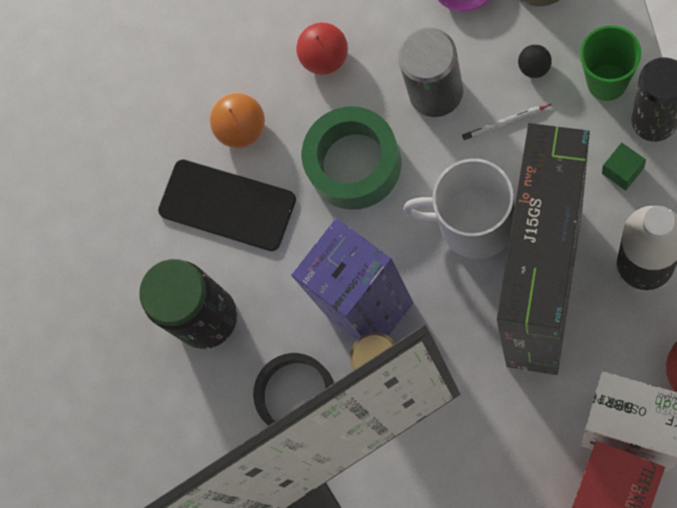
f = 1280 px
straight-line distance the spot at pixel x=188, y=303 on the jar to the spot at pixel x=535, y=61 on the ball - 495 mm
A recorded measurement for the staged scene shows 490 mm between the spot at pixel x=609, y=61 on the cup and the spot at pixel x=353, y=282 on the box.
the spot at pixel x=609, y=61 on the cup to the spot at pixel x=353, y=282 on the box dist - 490 mm
